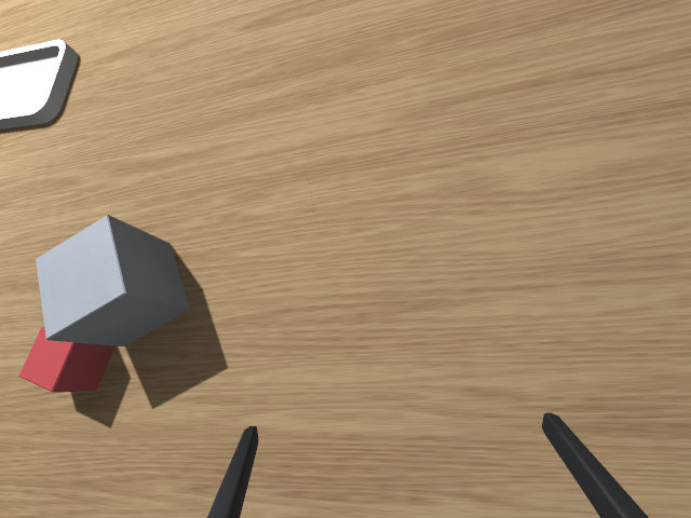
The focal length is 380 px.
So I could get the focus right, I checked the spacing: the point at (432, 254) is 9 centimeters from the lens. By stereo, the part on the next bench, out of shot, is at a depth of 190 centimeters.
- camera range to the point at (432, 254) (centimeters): 9
